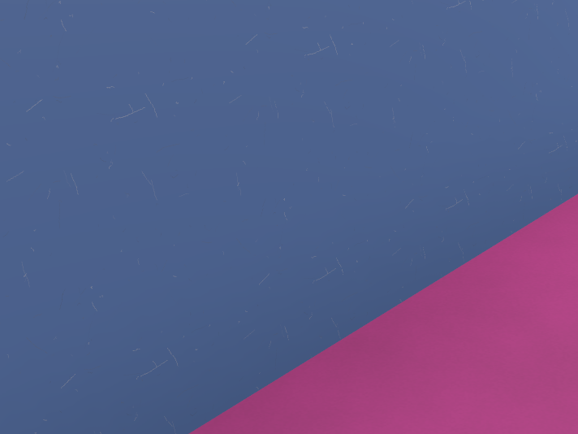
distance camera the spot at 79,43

203 millimetres

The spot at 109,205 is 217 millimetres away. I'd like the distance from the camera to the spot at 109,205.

217 millimetres

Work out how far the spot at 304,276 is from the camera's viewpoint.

265 millimetres

